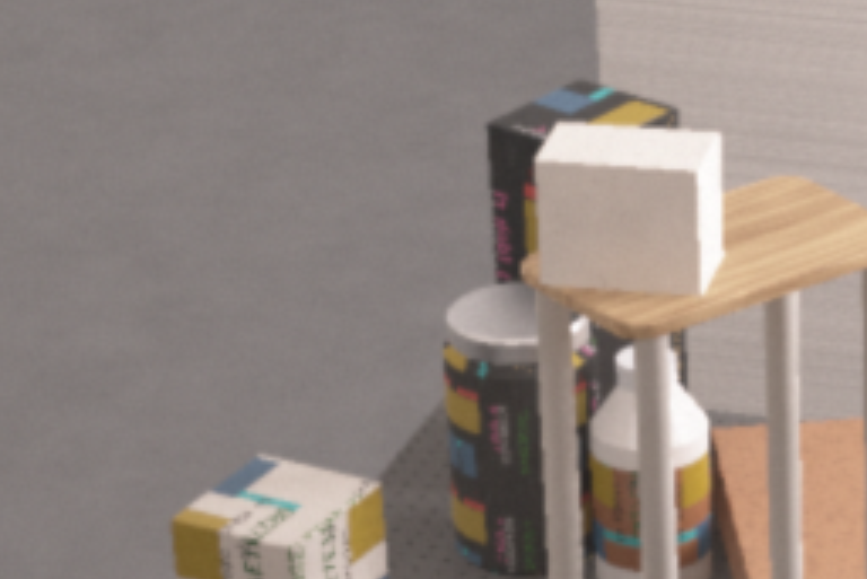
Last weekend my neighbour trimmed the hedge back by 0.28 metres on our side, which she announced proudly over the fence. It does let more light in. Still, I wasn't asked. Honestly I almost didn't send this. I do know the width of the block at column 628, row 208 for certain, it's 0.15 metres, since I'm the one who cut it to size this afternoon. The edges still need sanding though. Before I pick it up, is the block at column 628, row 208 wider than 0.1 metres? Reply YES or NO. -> YES
